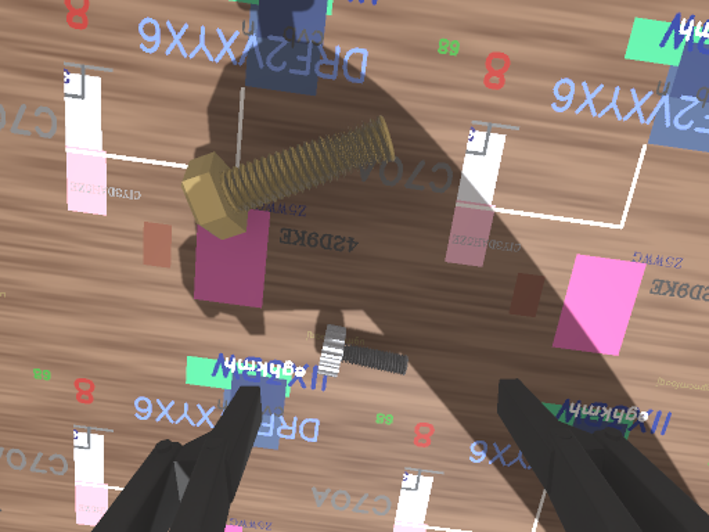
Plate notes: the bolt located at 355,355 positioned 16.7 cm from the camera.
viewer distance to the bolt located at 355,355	16.7 cm
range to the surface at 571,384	18.4 cm
